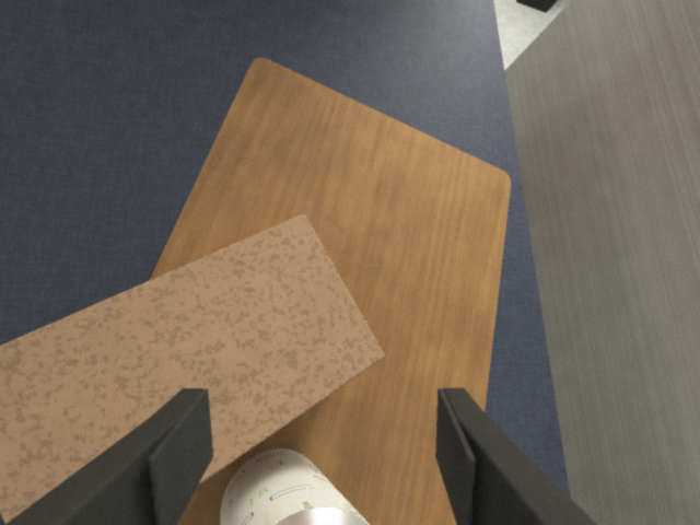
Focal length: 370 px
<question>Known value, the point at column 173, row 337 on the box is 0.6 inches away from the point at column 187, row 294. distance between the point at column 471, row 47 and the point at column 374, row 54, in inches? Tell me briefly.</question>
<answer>Straight line: 3.7 inches.</answer>
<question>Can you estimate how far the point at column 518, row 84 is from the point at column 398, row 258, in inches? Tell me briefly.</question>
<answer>18.6 inches</answer>
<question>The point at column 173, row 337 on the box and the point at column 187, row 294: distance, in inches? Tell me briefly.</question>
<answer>Using the given value, 0.6 inches.</answer>
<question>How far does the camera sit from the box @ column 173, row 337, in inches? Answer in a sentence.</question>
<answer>The camera is 4.9 inches from the box @ column 173, row 337.</answer>
